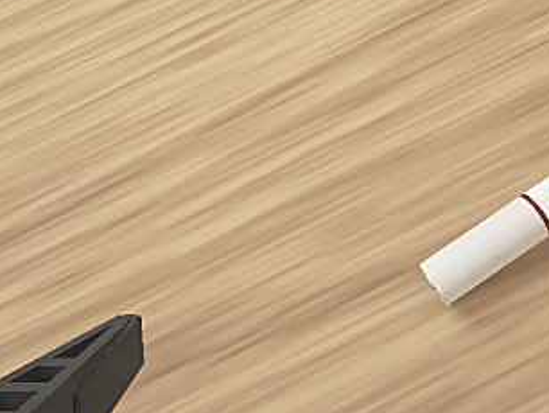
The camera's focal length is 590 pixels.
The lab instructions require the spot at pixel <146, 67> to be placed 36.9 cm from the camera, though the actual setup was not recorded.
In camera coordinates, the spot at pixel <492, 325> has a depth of 17.8 cm.
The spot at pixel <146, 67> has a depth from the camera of 23.1 cm.
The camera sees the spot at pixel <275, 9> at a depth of 22.2 cm.
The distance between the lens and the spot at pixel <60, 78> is 24 cm.
